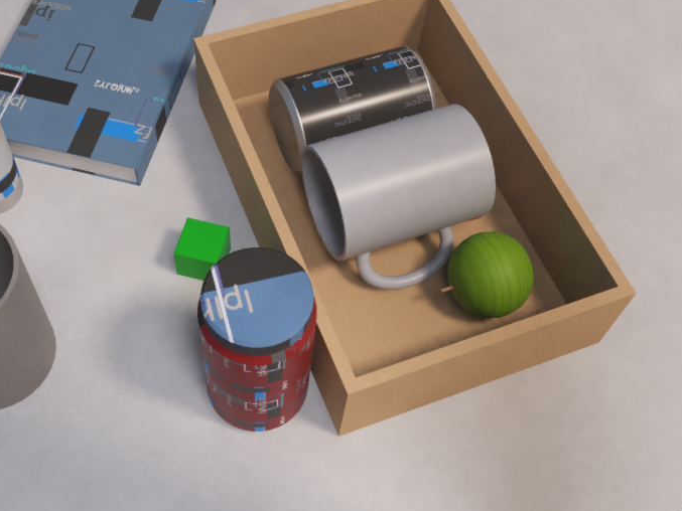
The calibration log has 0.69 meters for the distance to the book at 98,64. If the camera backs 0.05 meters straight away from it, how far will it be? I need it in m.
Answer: 0.74 meters
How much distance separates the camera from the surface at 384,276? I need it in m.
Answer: 0.625 meters
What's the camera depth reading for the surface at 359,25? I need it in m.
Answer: 0.692 meters
